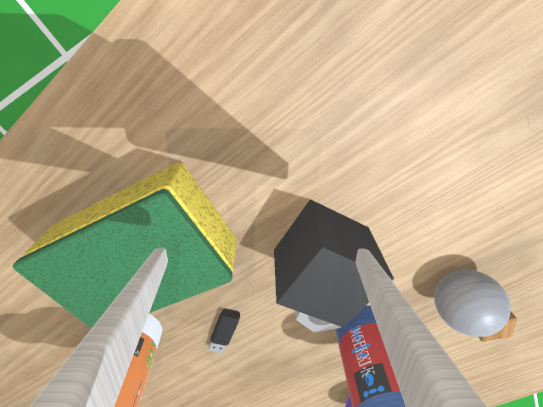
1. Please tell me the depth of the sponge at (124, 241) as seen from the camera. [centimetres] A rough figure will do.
~14 centimetres
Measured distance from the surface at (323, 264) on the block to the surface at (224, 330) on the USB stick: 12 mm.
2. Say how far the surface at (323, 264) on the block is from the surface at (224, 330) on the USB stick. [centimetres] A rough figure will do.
12 mm can't be right. It looks like about 12 centimetres.
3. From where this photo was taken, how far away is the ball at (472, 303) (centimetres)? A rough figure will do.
~17 centimetres
